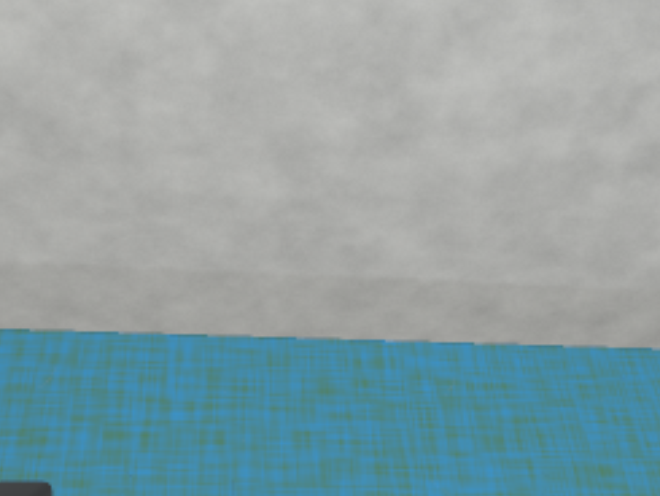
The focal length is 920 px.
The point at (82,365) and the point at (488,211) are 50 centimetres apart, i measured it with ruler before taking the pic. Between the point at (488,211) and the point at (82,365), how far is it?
50 centimetres
